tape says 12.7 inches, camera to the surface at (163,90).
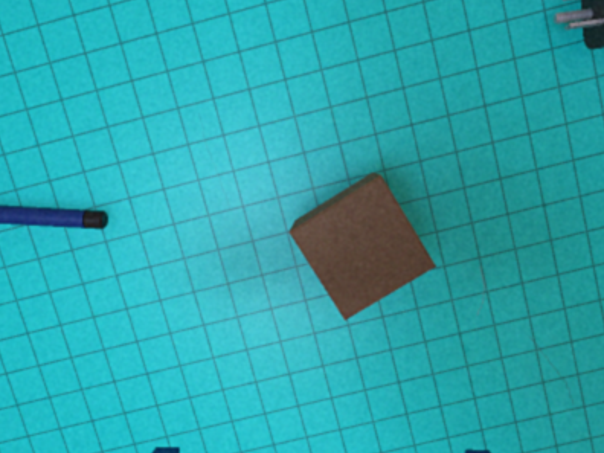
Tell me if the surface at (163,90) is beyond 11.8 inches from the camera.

Yes.

